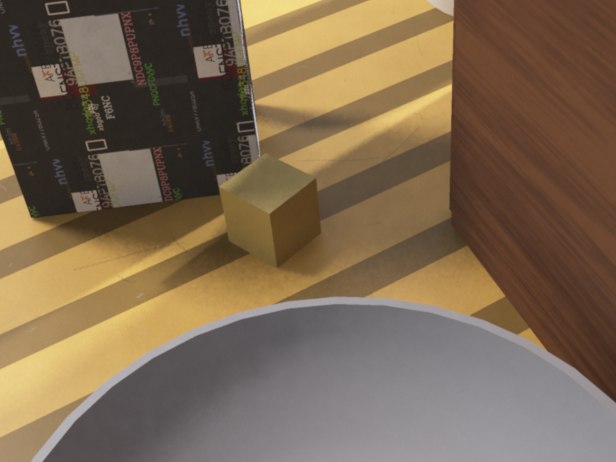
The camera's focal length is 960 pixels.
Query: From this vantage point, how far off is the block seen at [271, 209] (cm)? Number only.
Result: 34.1
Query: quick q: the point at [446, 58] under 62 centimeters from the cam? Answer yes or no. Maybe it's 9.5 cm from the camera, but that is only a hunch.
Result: Yes.
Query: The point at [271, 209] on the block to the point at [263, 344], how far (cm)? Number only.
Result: 6.7
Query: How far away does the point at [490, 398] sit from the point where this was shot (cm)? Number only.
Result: 27.6
